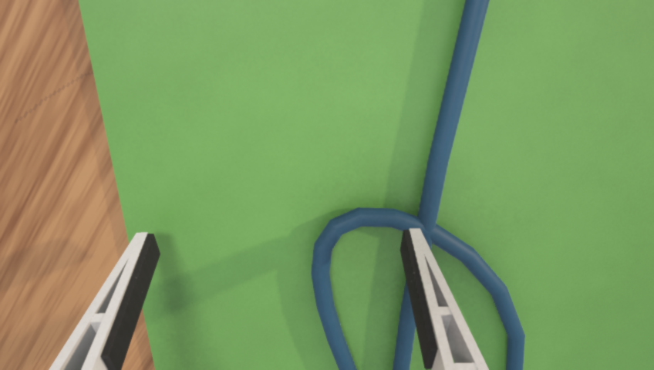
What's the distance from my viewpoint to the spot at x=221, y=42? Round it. about 0.12 meters
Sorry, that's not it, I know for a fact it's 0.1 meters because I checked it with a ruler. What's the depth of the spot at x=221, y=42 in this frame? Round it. 0.1 meters
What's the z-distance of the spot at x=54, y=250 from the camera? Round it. about 0.12 meters
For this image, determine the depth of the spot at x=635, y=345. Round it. about 0.15 meters
